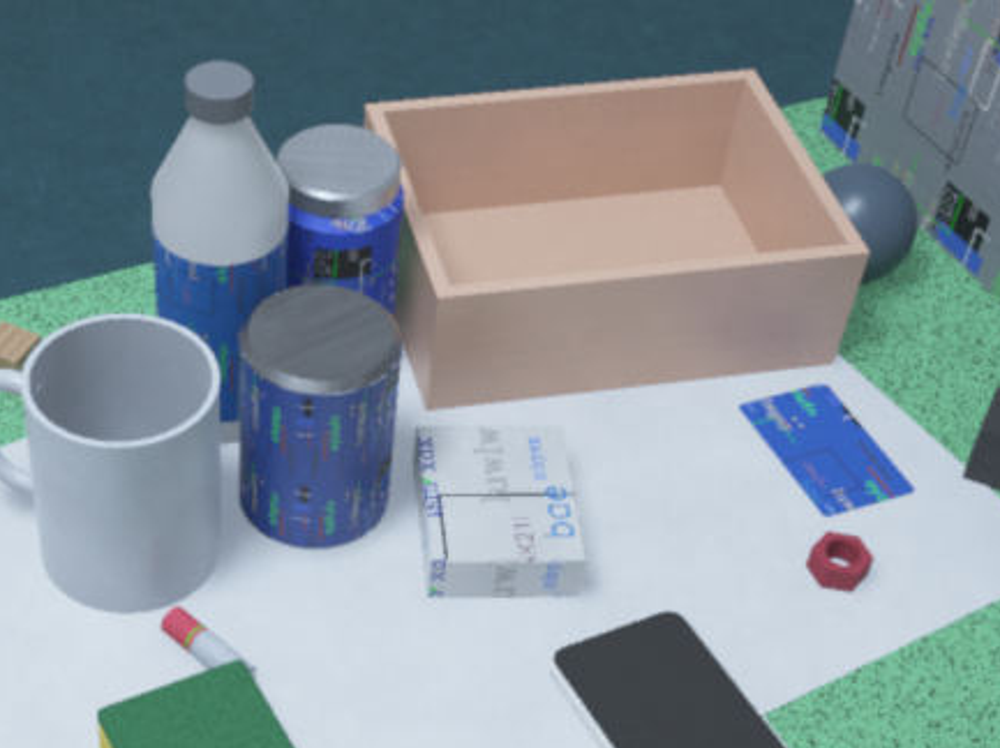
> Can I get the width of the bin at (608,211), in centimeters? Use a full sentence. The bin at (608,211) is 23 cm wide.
The physical width of the bin at (608,211) comes out to 23 cm.
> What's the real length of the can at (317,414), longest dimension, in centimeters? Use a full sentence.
Along its longest axis, the can at (317,414) measures 12.5 cm.
